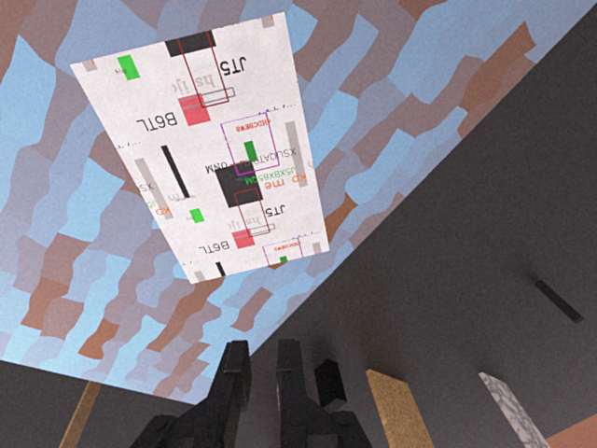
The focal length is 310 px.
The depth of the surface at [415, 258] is 169 centimeters.
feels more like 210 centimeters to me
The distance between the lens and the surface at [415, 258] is 169 centimeters.
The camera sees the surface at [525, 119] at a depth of 133.3 centimeters.
